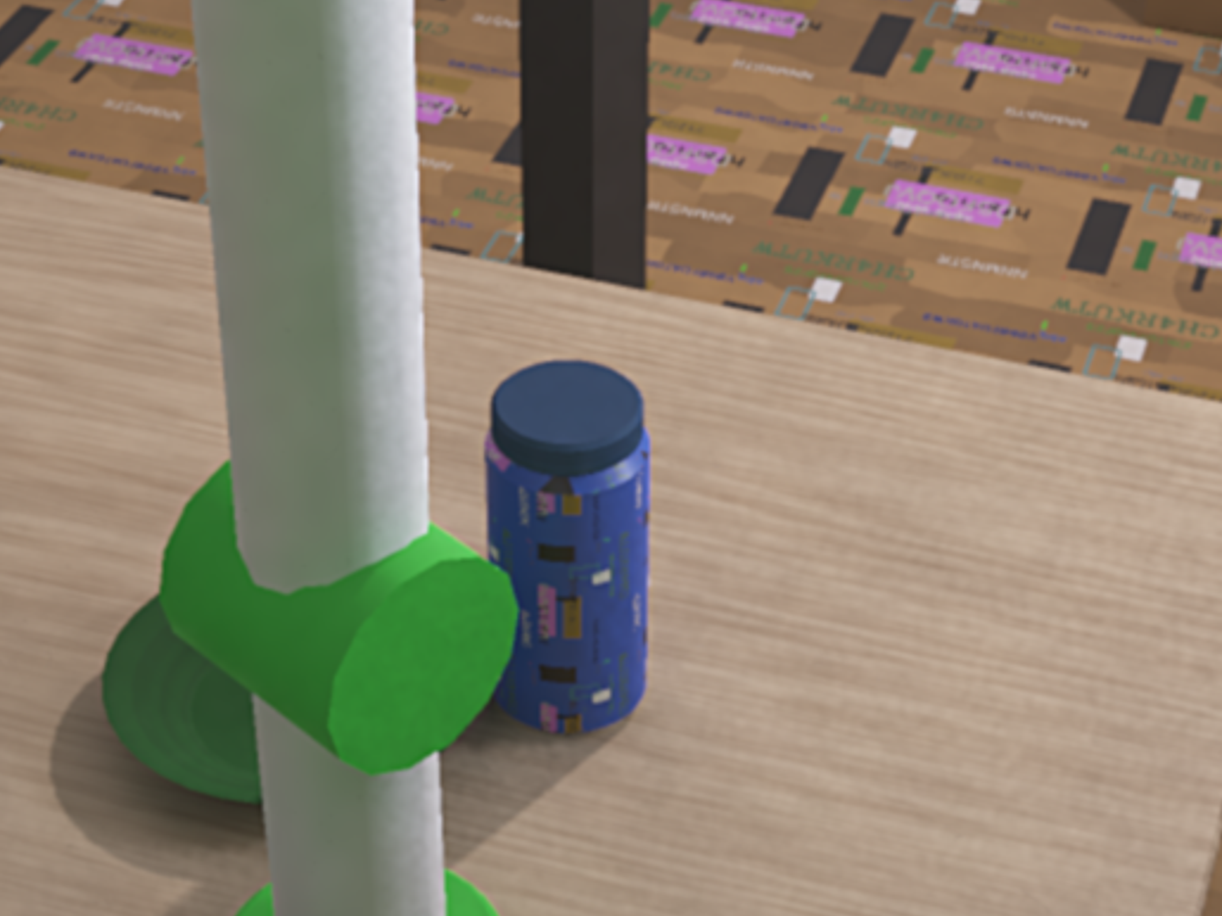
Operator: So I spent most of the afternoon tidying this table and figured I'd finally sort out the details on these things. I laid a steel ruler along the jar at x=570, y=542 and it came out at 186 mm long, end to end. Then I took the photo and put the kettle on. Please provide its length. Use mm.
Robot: 186 mm.
